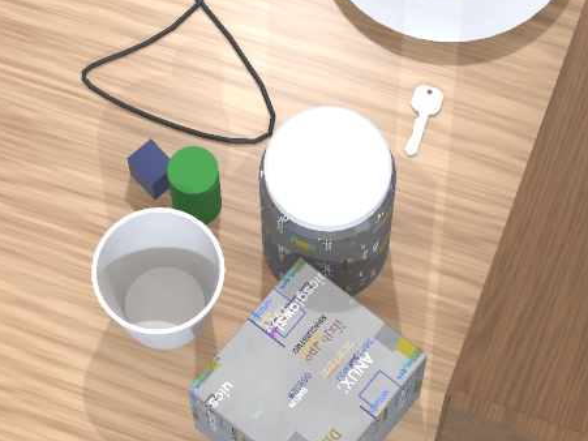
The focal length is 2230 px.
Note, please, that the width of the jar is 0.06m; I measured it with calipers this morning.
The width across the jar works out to 0.06m.
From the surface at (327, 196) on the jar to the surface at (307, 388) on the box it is 0.09m.
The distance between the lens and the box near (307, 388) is 0.99m.
